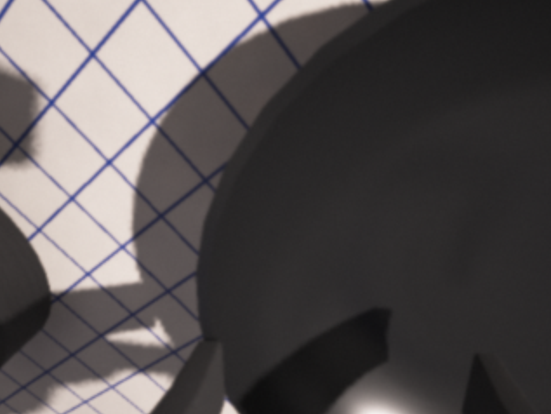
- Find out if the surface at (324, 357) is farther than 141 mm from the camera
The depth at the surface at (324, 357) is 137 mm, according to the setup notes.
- Nope
